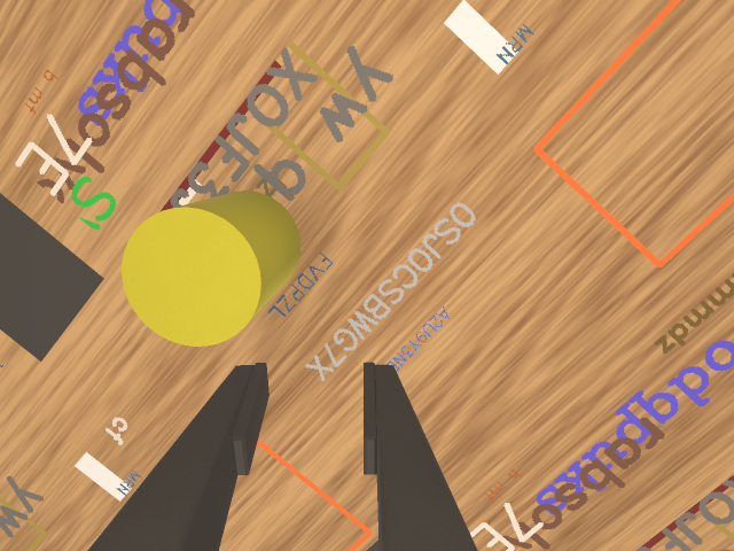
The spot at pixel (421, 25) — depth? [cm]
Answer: 16.8 centimeters
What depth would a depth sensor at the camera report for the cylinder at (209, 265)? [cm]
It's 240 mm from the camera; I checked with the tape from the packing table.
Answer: 24 centimeters
